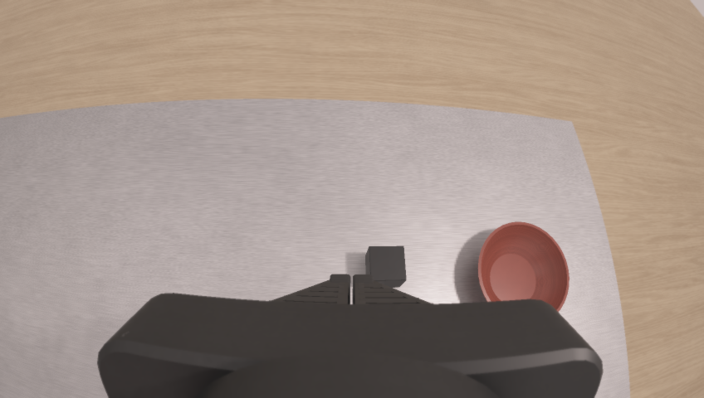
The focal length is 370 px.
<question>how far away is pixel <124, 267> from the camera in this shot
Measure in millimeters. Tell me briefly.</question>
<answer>319 millimetres or so.</answer>
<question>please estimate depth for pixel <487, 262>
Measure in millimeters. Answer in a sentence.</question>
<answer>Pixel <487, 262> sits about 343 millimetres away.</answer>
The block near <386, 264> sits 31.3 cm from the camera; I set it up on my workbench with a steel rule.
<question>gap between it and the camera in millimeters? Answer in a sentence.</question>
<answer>No need to estimate: it's 313 millimetres.</answer>
